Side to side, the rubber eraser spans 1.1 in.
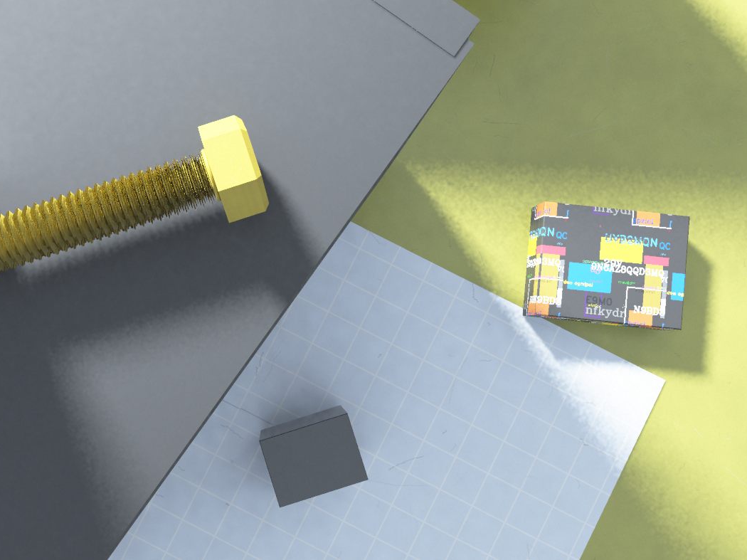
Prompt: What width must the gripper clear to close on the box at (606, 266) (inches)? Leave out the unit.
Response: 3.7

